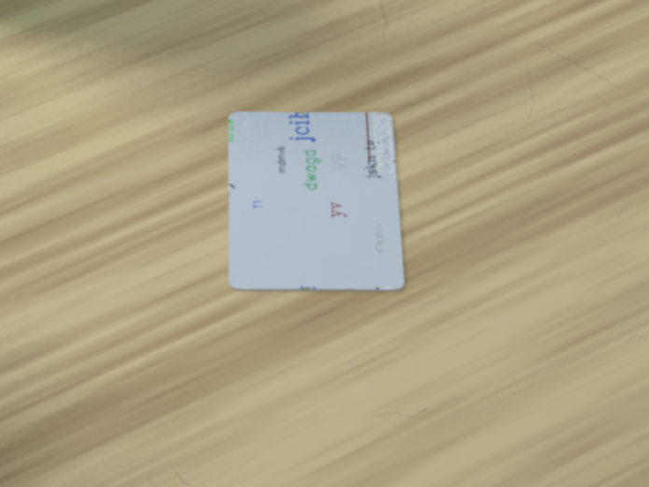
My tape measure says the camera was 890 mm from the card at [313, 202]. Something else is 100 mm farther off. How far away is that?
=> 990 mm.
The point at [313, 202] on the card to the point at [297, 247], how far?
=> 22 mm.
